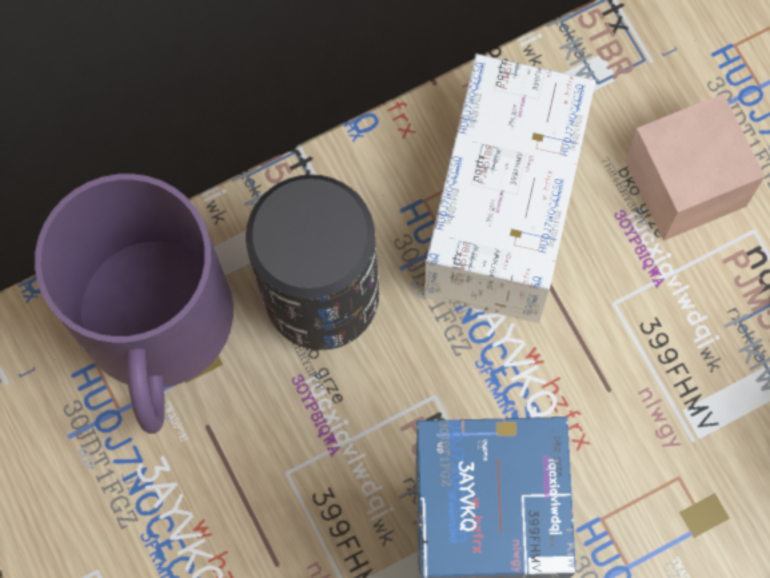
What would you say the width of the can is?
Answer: roughly 6.2 cm
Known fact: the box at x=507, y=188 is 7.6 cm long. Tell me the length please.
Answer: 7.6 cm
